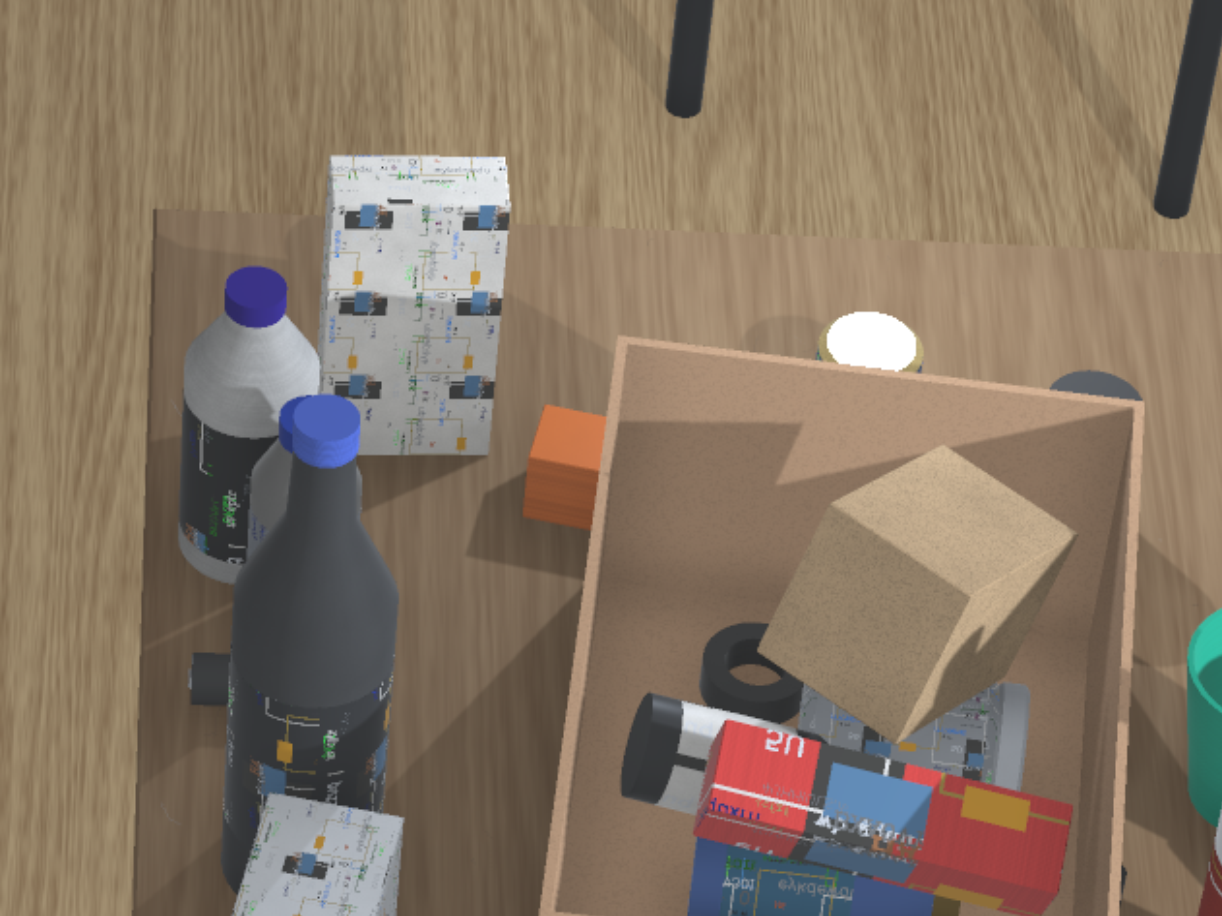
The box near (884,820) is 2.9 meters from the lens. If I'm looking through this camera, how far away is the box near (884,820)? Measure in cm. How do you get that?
Distance = 290.0 cm (from the question)
Answer: 290.0 cm
